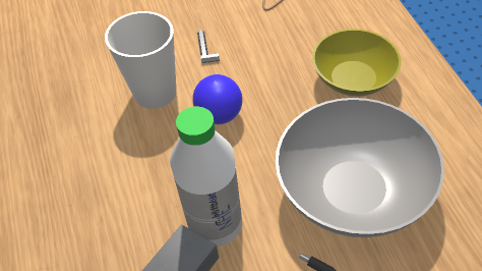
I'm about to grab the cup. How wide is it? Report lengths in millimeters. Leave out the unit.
64
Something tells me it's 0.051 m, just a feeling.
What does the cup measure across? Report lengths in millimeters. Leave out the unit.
64
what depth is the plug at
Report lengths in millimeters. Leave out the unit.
544
